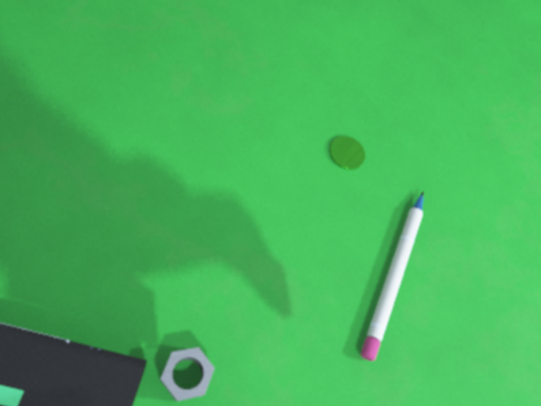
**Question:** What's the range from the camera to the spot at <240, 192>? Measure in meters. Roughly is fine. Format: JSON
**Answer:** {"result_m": 0.26}

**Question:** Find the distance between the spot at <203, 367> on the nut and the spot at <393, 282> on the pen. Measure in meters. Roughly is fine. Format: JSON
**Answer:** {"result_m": 0.1}

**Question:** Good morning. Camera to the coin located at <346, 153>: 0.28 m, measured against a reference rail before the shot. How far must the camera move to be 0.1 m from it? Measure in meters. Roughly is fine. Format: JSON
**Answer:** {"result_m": 0.18}

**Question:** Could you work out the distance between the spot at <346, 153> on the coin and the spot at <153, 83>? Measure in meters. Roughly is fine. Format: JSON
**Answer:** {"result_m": 0.11}

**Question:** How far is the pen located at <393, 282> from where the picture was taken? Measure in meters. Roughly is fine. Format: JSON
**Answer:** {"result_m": 0.25}

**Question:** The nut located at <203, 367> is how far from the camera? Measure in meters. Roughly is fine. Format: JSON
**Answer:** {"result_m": 0.21}

